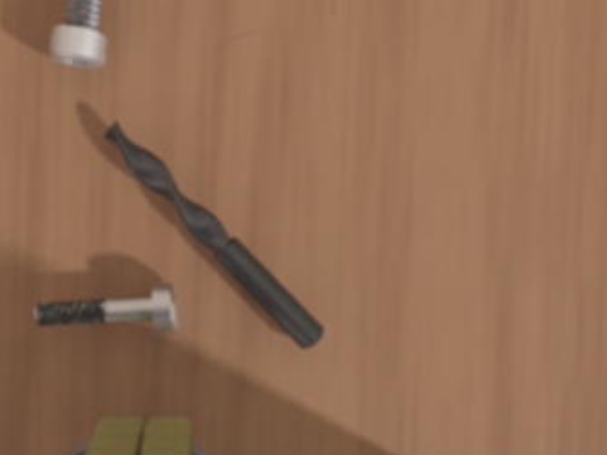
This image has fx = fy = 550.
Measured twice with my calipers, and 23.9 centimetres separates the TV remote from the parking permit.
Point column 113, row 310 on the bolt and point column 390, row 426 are 7.4 centimetres apart.
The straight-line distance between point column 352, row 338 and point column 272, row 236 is 3.2 centimetres.
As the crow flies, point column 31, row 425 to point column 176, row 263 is 5.3 centimetres.
